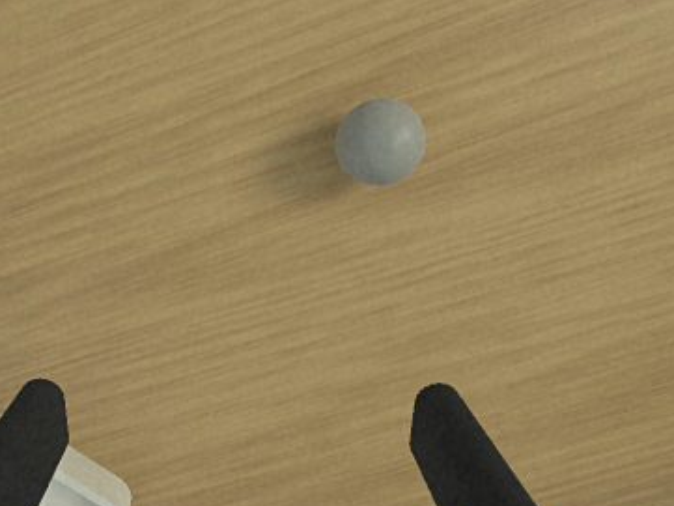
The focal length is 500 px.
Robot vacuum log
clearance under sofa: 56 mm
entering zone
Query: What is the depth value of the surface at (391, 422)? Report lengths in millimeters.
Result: 358 mm
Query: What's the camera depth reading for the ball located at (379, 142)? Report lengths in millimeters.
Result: 253 mm
